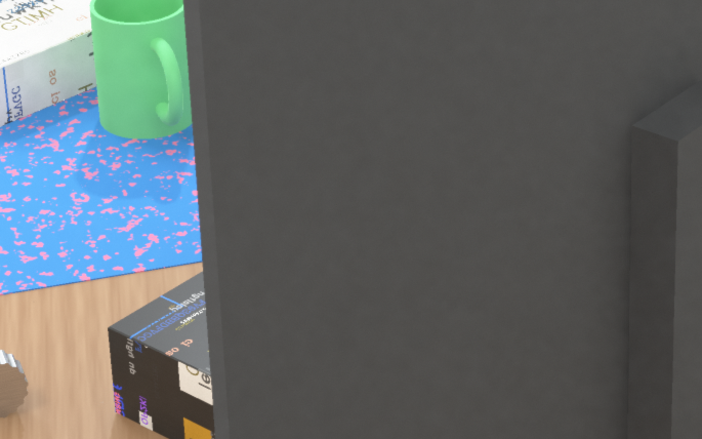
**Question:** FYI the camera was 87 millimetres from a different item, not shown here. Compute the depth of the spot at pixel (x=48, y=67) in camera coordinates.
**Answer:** 1871 millimetres

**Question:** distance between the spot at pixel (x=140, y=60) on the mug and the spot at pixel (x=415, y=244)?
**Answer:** 698 millimetres

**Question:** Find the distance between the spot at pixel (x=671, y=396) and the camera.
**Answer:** 1300 millimetres

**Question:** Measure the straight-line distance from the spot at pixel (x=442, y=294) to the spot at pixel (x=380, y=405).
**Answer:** 54 millimetres

